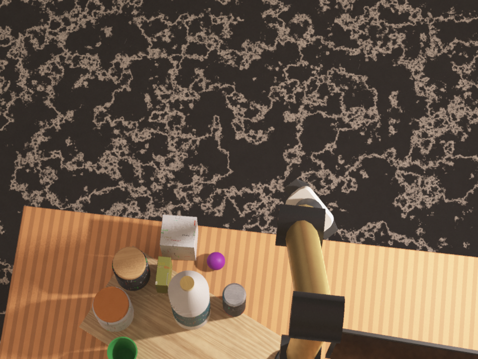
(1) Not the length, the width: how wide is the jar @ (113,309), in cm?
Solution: ~8 cm
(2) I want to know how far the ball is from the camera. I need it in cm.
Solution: ~292 cm
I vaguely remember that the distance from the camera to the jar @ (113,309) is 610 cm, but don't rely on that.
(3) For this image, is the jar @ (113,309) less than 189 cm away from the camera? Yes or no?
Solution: no
